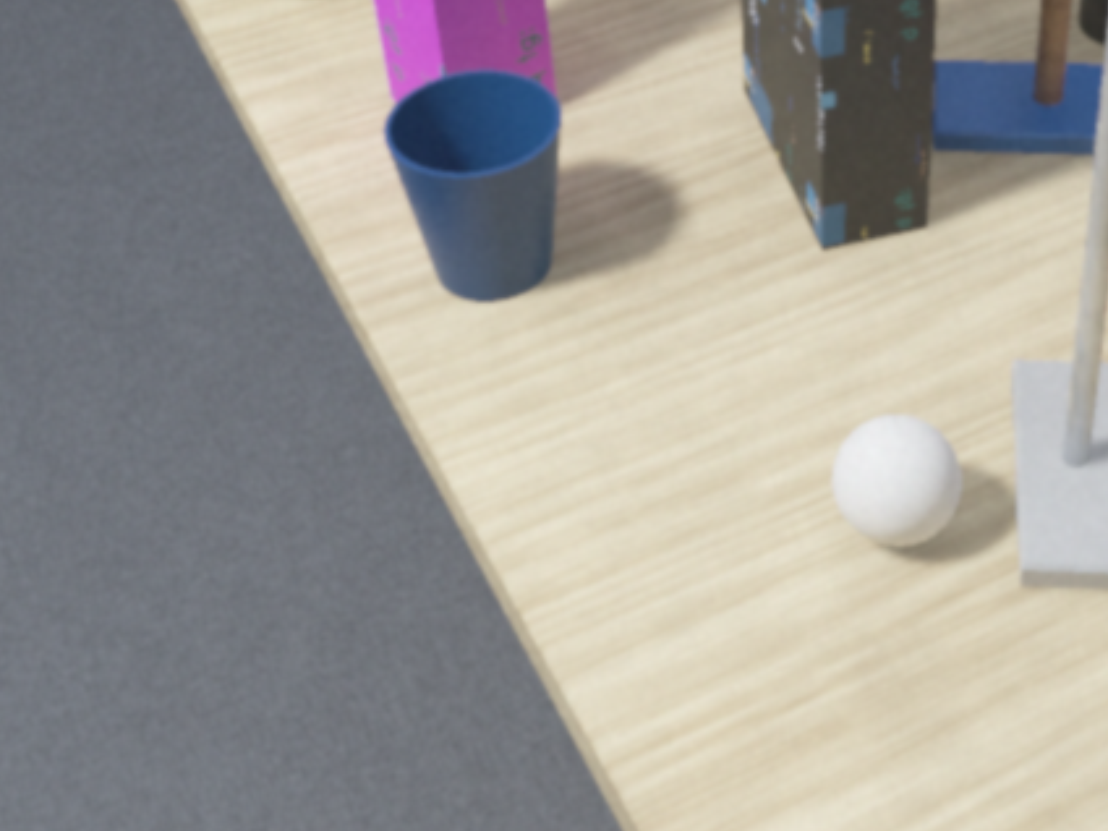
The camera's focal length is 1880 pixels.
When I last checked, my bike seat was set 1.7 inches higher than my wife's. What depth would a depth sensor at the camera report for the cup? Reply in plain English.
The z-distance from the camera to the cup is 36 inches.
